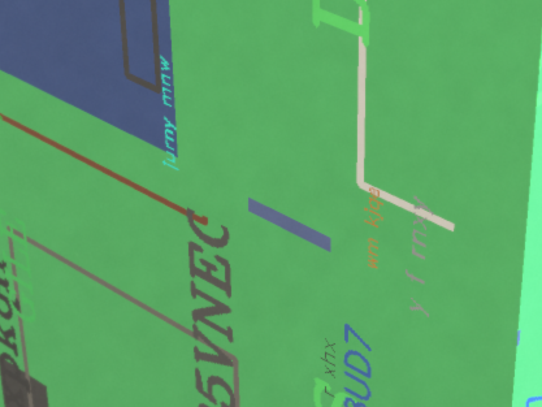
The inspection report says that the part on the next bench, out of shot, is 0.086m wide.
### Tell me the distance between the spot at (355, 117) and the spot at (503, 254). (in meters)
Somewhere around 0.019m.

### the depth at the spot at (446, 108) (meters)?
The camera is 0.152m from the spot at (446, 108).

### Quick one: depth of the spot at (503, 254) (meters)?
Depth: 0.154m.

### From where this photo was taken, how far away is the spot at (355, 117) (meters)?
I'd estimate 0.16m.

